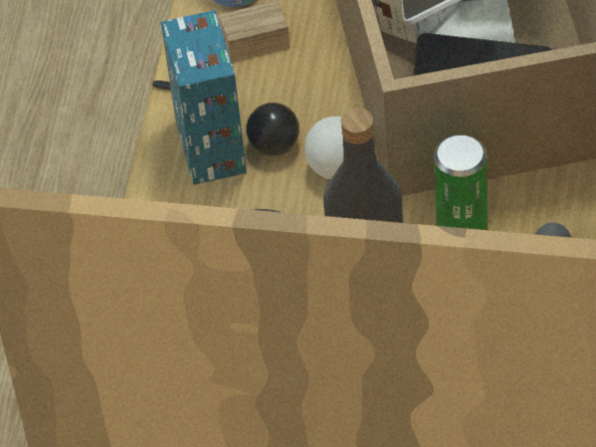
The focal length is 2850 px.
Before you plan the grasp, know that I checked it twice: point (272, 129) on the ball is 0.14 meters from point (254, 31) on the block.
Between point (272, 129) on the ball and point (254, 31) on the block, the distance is 0.14 meters.
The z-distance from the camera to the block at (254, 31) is 2.82 meters.
